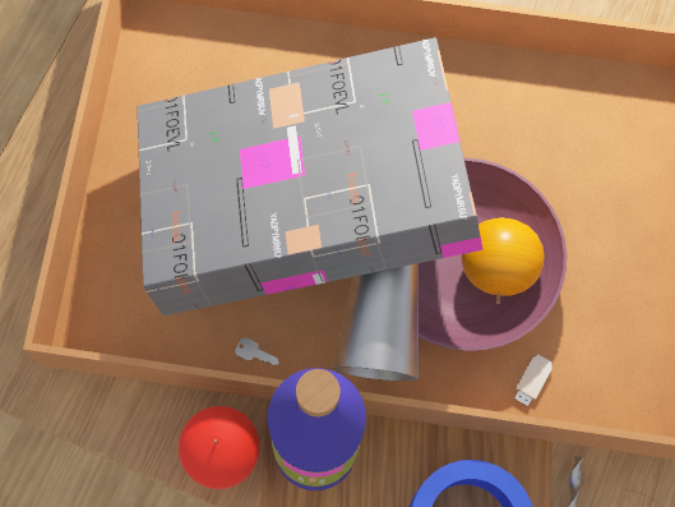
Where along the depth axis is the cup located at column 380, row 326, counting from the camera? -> Roughly 102.5 centimeters.
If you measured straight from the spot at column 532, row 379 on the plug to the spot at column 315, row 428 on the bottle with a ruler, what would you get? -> Roughly 31.3 centimeters.
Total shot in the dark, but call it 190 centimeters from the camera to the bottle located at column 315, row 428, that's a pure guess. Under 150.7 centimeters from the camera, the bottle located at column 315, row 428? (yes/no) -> Yes.
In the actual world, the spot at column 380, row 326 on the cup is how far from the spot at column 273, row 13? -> Roughly 38.3 centimeters.
